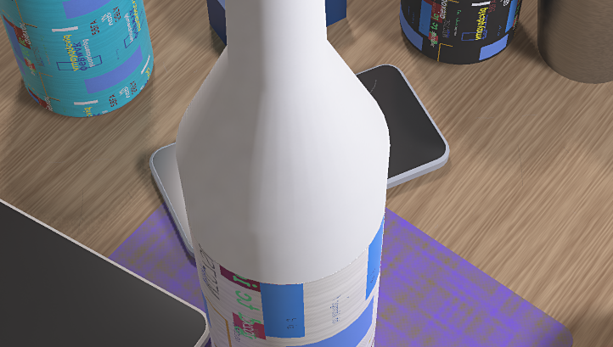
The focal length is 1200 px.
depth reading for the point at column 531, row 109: 66 centimetres.
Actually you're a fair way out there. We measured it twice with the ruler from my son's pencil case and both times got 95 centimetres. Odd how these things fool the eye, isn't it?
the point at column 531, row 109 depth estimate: 95 centimetres.
